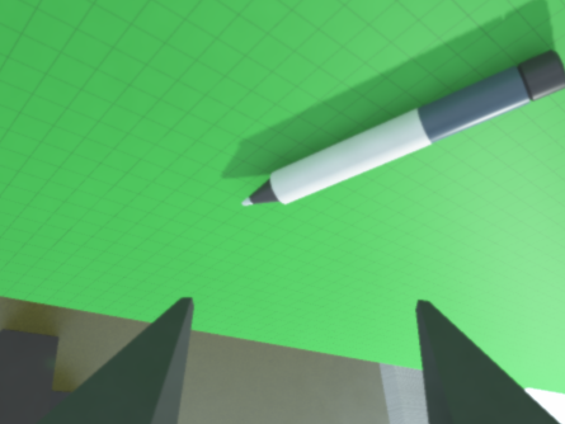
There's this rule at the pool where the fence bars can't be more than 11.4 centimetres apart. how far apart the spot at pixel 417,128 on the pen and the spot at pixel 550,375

42.9 centimetres

